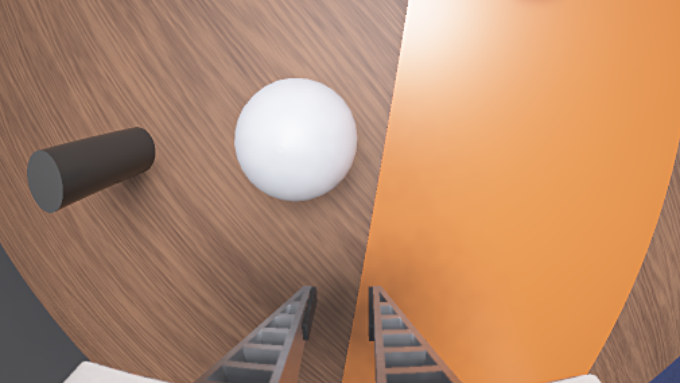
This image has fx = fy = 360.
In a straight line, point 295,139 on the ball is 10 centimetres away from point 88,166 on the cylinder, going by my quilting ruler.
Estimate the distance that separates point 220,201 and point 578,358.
27.7 centimetres

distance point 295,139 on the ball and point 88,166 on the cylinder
10 centimetres

